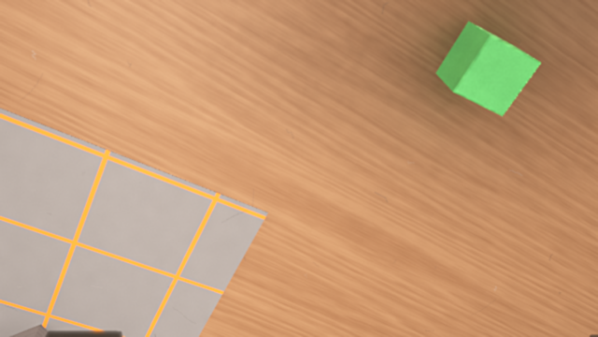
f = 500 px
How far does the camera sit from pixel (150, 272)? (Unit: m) 0.242
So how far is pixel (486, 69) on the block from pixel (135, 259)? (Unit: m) 0.175
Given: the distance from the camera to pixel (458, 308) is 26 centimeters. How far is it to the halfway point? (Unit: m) 0.13
